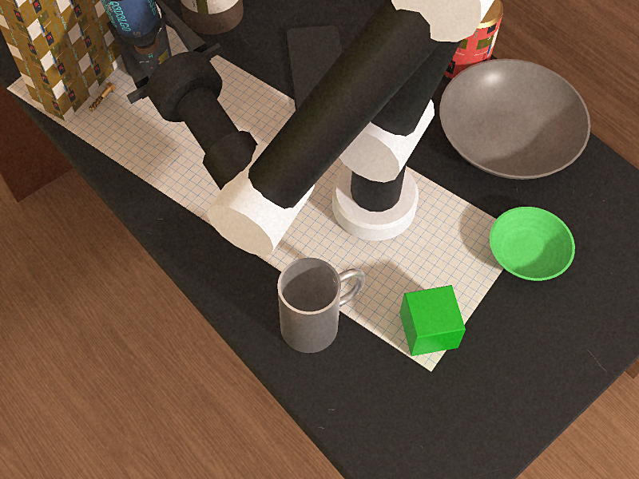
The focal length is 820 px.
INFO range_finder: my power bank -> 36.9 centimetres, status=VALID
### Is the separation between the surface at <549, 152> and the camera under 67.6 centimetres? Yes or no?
no

